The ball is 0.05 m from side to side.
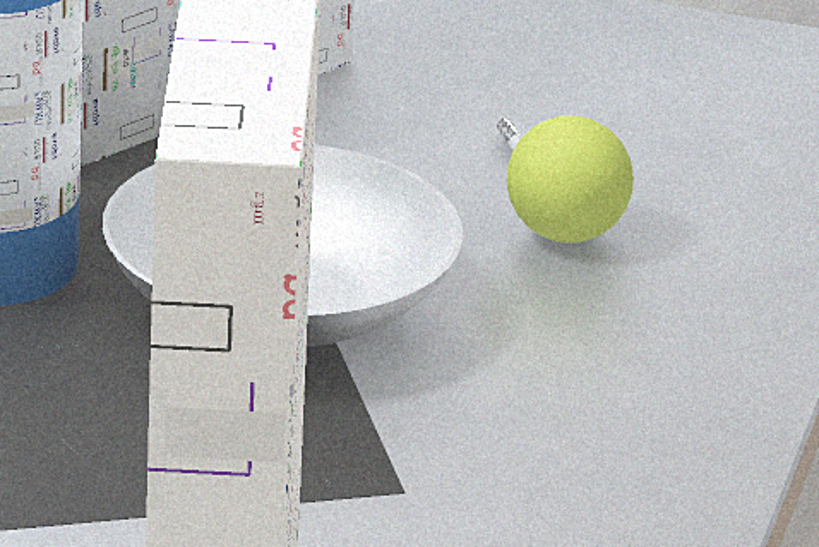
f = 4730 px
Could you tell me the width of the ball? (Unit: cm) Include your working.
True size ≈ 5.0 cm (your figure)
There's nothing to calculate: the width is 5.0 cm.
